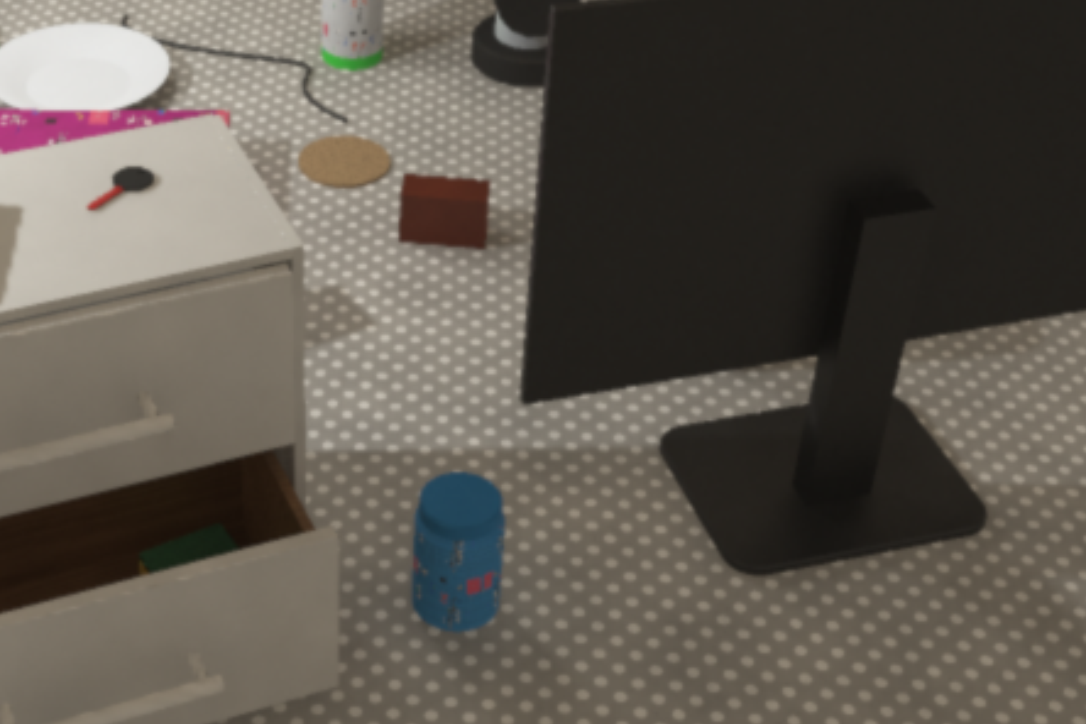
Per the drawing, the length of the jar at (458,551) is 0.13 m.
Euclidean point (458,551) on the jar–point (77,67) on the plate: 1.02 m
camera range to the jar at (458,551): 1.48 m
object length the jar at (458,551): 0.13 m
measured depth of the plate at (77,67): 2.28 m
